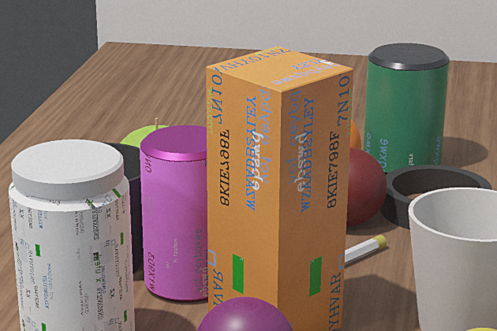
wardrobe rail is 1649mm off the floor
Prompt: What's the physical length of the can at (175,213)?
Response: around 132mm

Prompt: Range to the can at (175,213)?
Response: around 874mm

